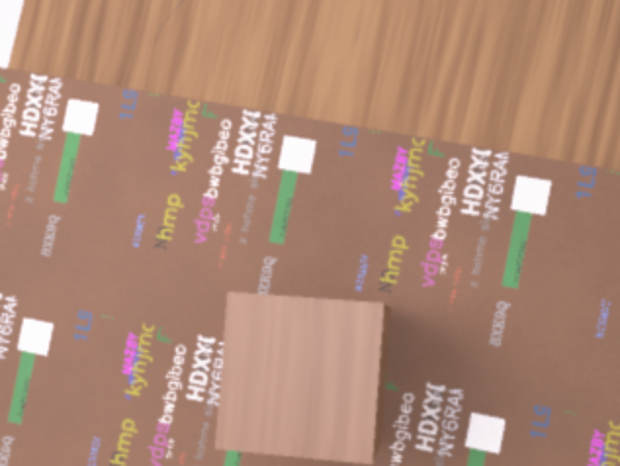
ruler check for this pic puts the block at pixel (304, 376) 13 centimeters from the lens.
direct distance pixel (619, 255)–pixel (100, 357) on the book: 9 centimeters
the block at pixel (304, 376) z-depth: 13 centimeters
